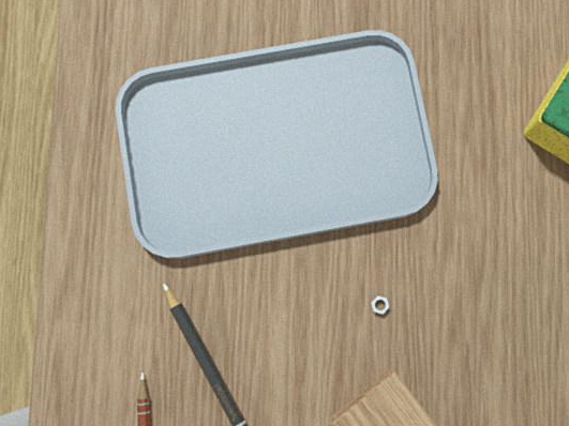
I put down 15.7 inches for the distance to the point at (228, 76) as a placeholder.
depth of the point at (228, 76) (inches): 16.2
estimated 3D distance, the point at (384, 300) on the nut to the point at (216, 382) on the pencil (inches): 4.3
